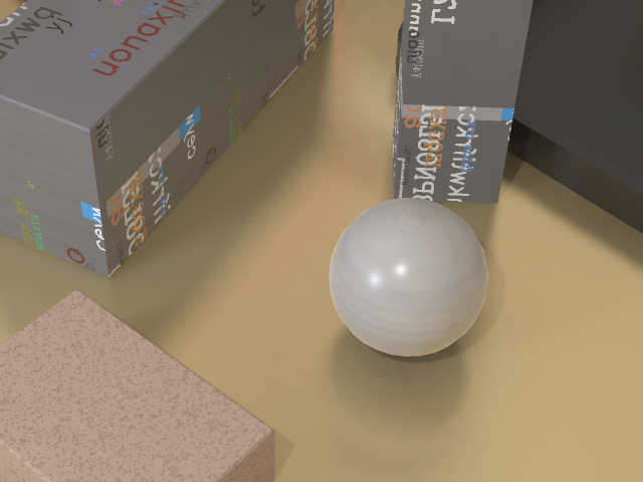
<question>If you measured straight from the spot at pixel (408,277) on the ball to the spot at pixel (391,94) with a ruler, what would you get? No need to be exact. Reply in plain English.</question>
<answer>The distance is about 17 cm.</answer>
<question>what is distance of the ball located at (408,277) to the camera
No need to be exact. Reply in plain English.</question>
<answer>The depth is 43 cm.</answer>
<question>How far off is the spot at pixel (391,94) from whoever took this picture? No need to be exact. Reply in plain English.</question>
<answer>I'd say 57 cm.</answer>
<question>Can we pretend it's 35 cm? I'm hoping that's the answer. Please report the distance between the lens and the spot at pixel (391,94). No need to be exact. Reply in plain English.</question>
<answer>57 cm, roughly.</answer>
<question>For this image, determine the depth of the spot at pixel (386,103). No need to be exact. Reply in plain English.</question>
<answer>It's roughly 57 cm from the lens.</answer>
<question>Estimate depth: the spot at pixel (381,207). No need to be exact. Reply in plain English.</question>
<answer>Close to 45 cm.</answer>
